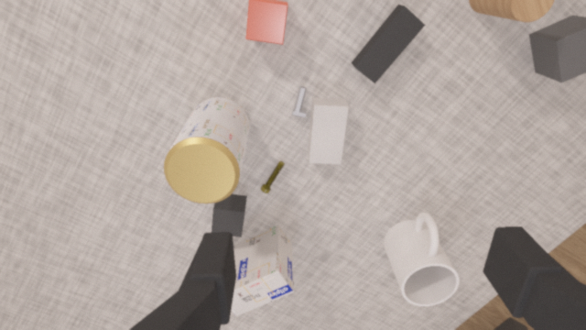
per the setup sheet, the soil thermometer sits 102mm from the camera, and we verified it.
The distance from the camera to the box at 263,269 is 433mm.
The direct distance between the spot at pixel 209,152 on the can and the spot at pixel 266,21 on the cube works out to 136mm.
